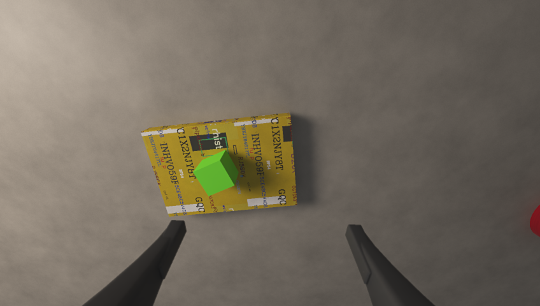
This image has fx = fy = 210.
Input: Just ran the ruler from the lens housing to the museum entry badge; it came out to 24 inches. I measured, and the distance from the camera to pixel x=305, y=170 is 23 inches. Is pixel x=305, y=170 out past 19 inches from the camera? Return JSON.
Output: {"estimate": true}
